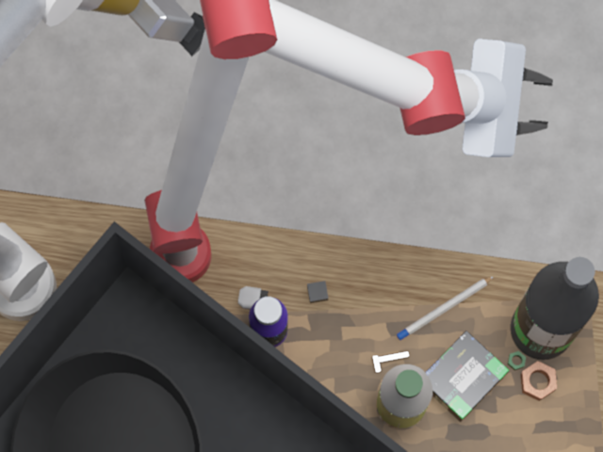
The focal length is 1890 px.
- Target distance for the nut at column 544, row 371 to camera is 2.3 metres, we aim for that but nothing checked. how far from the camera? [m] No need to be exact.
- It's about 2.2 metres away.
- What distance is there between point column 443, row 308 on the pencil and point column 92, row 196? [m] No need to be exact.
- Roughly 1.1 metres.
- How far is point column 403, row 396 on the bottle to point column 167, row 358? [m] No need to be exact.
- ~0.3 metres
